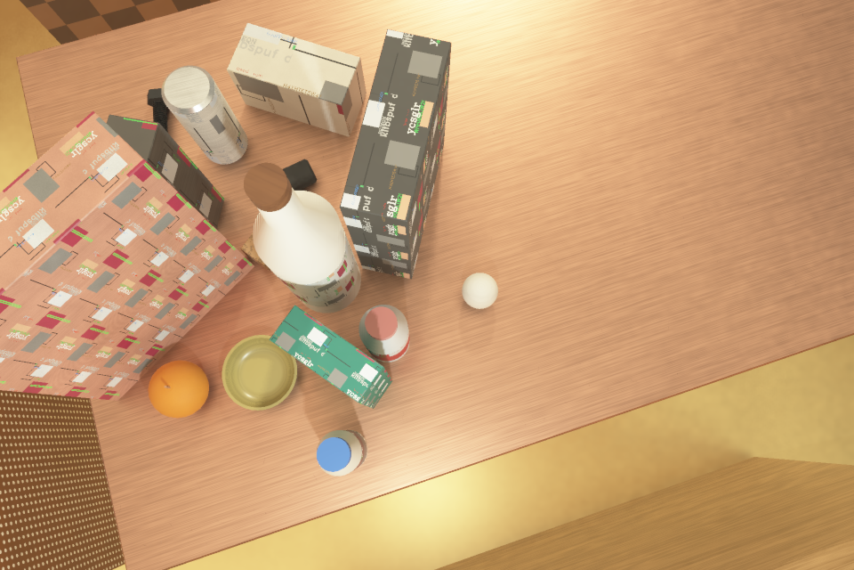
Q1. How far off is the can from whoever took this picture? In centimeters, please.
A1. 65.5 centimetres

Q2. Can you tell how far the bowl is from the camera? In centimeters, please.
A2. 71.6 centimetres

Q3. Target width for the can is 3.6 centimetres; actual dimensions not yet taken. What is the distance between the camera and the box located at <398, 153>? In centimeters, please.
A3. 54.9 centimetres

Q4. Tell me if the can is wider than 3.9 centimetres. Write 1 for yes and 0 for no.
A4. 1

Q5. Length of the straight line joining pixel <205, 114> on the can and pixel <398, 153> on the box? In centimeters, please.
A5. 23.3 centimetres

